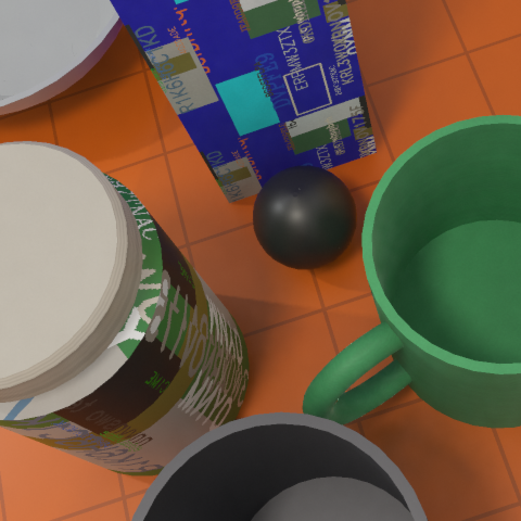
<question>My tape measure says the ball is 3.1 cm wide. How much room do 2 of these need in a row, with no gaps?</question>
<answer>6.2 cm</answer>
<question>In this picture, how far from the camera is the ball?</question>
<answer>25.3 cm</answer>
